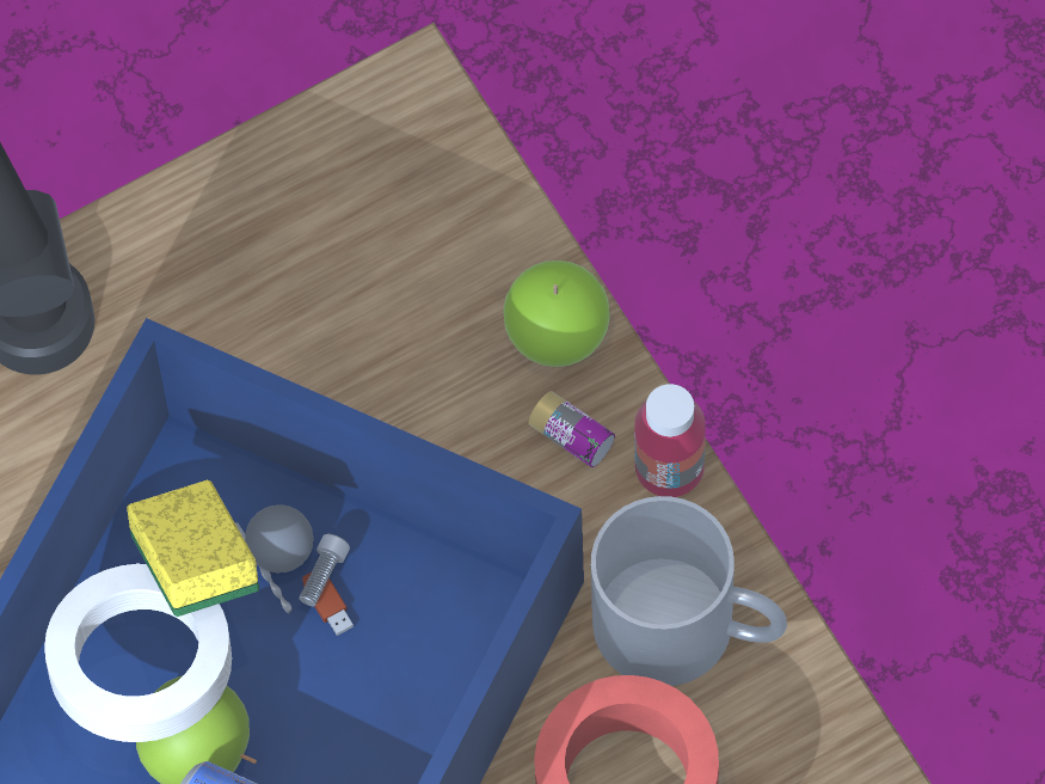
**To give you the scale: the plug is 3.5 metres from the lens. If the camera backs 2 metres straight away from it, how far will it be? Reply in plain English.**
That would be 5.5 metres.

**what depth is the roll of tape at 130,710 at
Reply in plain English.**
The camera is 3.38 metres from the roll of tape at 130,710.

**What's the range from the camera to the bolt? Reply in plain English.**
3.5 metres.

